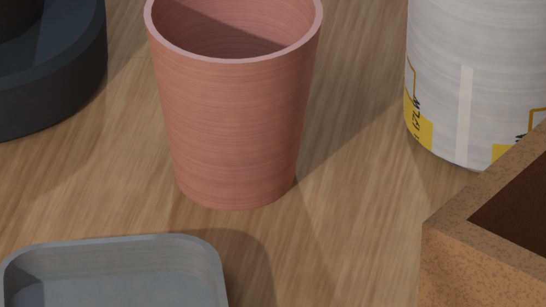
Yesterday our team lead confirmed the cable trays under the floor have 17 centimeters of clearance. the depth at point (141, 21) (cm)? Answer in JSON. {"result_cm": 104.7}
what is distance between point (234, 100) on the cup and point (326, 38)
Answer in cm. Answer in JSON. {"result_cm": 15.7}
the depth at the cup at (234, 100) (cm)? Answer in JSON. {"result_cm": 88.9}
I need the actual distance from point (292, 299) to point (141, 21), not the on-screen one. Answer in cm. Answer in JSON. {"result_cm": 21}
